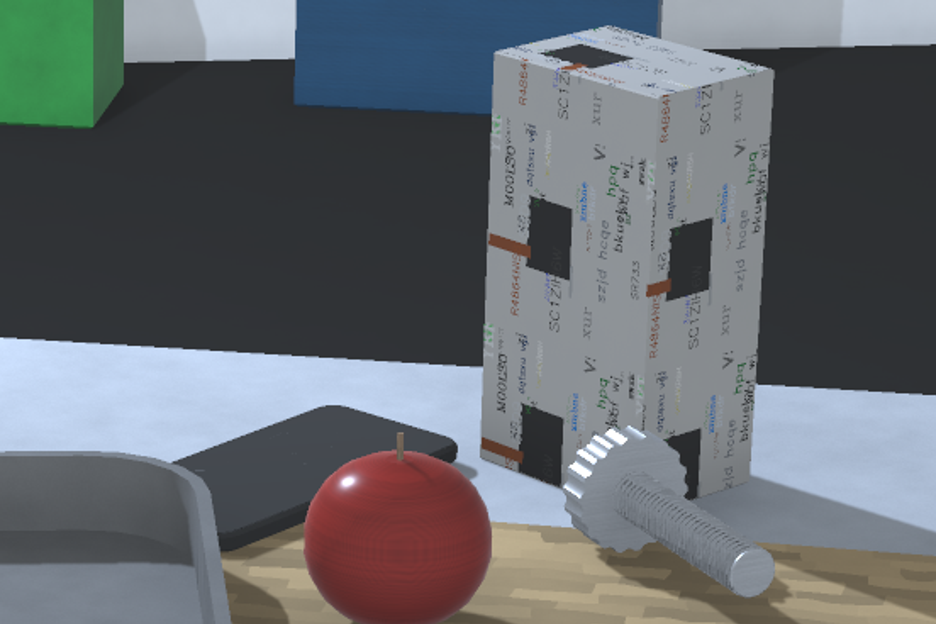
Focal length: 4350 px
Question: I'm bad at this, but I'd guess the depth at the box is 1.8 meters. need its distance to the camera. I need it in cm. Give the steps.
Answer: True span ~ 11.1 cm
Opposite edges: (487, 253), (761, 269)
Apparent span = sqrt((761 - 487)**2 + (269 - 253)**2) = 274 px
Depth = focal length * true span / apparent span = 4350 * 11.1 / 274 = 176.2 cm
